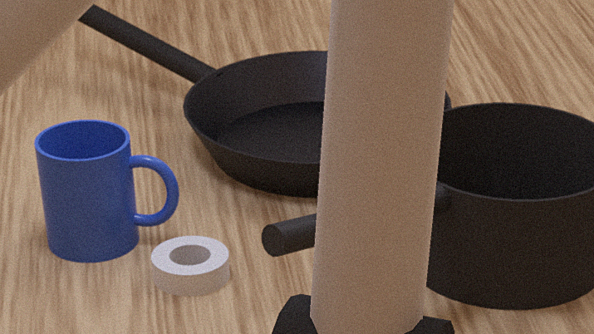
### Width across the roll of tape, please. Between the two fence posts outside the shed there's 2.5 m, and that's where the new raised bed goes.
0.058 m

